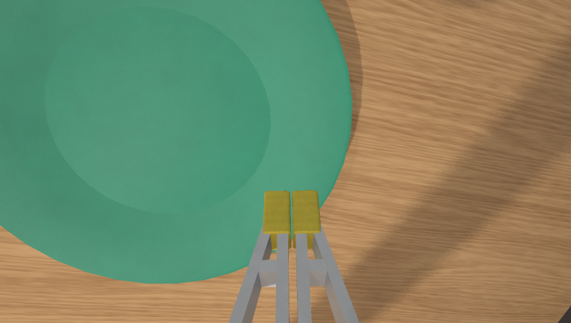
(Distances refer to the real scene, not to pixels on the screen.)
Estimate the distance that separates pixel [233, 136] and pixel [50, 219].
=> 14.4 centimetres
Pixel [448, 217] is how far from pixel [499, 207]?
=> 5.1 centimetres
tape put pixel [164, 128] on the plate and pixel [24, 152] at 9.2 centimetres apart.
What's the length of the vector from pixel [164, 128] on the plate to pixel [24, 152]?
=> 9.2 centimetres
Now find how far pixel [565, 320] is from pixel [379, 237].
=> 29.4 centimetres
